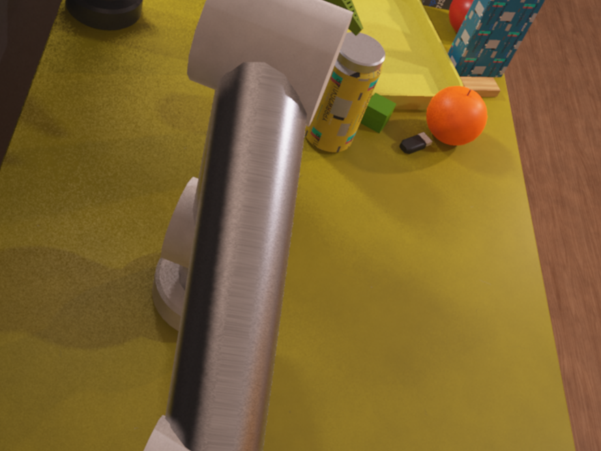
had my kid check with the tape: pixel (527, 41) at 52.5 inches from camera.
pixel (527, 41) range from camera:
52.5 inches
